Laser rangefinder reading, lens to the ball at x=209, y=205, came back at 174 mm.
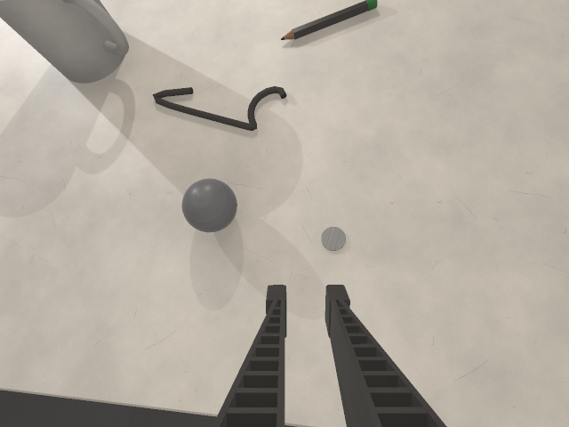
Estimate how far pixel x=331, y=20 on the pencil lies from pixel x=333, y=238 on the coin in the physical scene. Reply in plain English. 156 mm
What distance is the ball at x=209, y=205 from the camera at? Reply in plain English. The camera is 174 mm from the ball at x=209, y=205.
